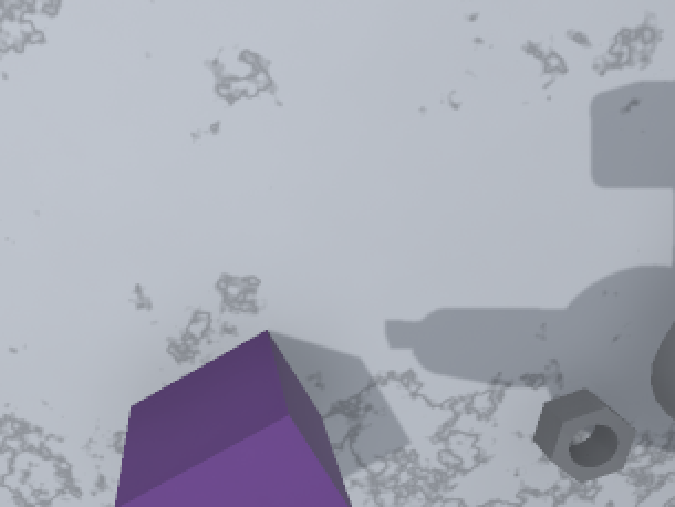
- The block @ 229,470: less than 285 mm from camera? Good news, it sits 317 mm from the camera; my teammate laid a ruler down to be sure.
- No
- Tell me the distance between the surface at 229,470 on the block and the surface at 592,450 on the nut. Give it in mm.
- 242 mm
